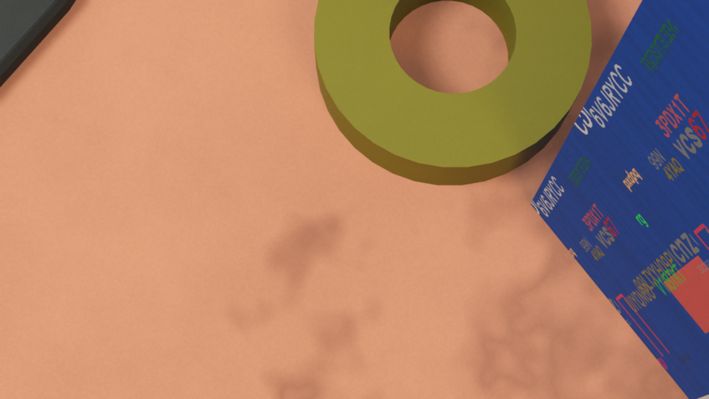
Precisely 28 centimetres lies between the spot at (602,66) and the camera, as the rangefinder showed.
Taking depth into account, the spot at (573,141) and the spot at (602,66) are 6 centimetres apart.
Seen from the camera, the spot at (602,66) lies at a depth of 28 centimetres.
